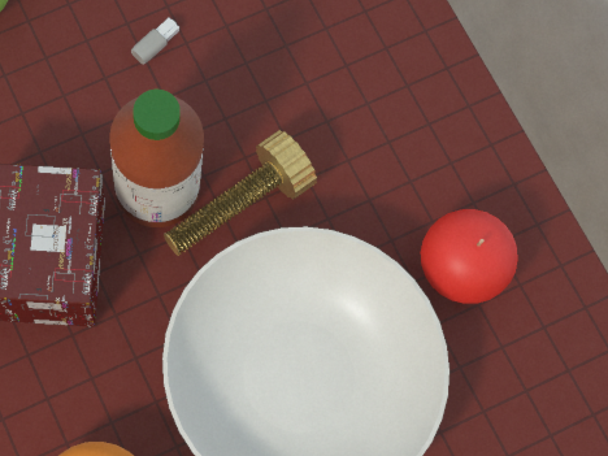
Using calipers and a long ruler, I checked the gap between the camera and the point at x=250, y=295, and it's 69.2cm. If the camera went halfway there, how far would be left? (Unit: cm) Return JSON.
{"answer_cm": 34.6}
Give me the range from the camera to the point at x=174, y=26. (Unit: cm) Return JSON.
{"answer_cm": 73.3}
